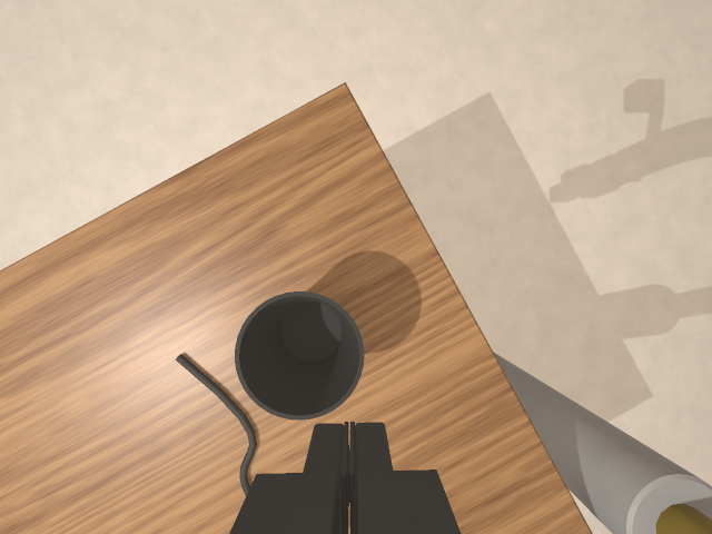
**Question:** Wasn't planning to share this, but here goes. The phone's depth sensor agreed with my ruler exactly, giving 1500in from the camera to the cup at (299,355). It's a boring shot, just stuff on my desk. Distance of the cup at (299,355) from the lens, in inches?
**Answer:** I think there's been a mix-up: it looks like 12.7in, not 1500in.

